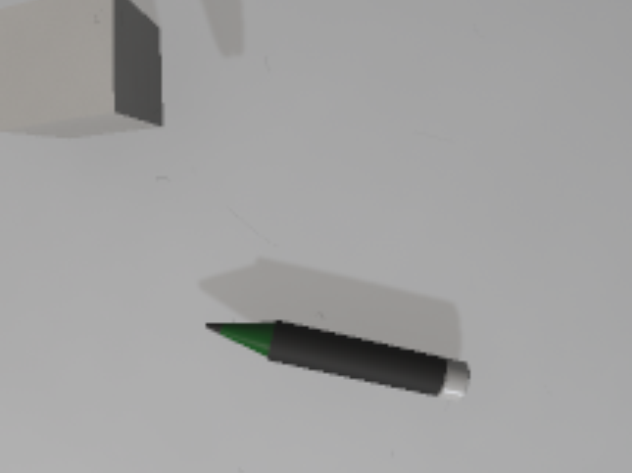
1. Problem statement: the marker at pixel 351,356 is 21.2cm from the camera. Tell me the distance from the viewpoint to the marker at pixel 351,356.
21.2cm.
